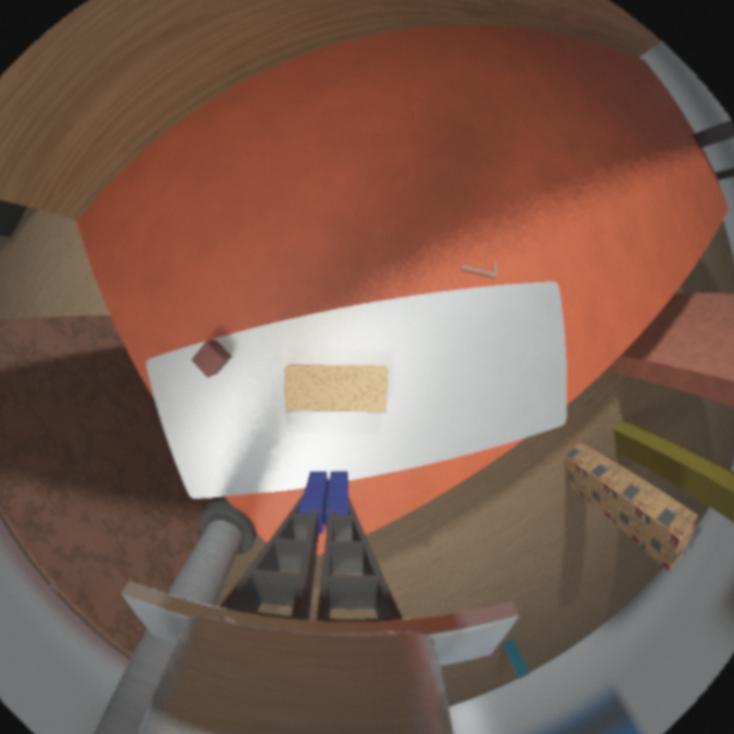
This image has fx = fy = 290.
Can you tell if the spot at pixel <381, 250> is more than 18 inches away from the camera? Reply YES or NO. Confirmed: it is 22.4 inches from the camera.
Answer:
YES
